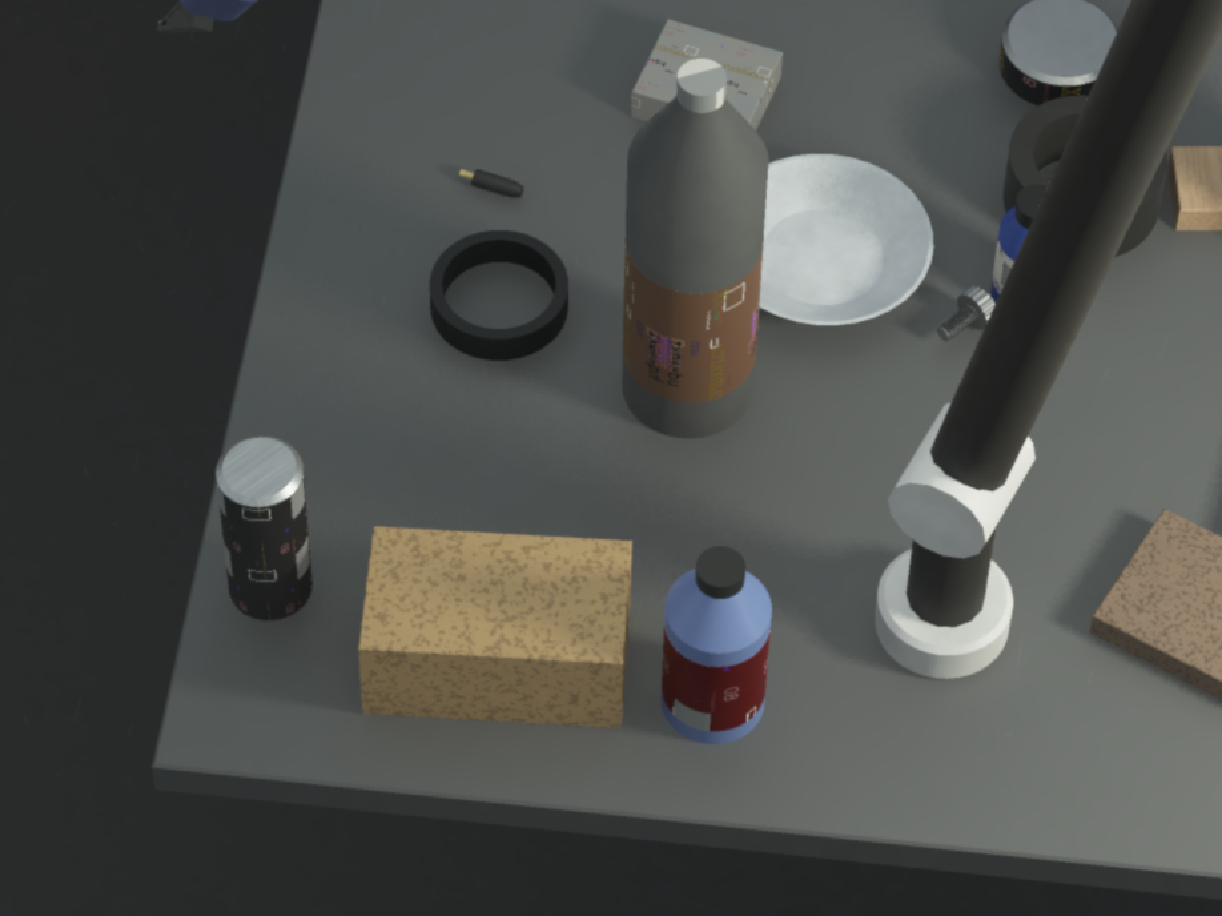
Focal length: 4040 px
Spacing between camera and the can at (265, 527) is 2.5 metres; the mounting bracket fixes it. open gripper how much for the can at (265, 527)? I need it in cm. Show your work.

Depth = 250.0 cm (from the question)
Edge pixels: (222, 532), (307, 525)
Apparent size = √((307 - 222)² + (532 - 525)²) = 85 px
Physical size = depth · apparent size / focal length = 250.0 · 85 / 4040 = 5.3 cm
